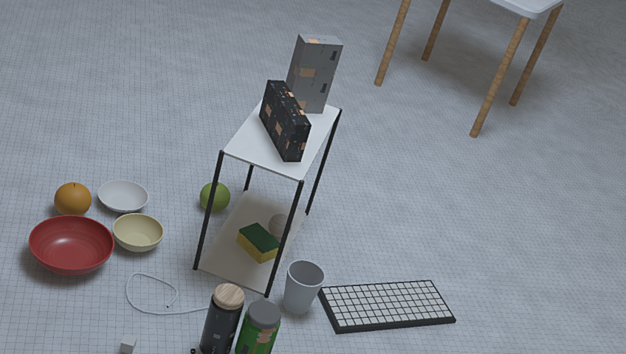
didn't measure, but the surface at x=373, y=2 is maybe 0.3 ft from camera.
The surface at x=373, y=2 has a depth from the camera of 10.7 ft.
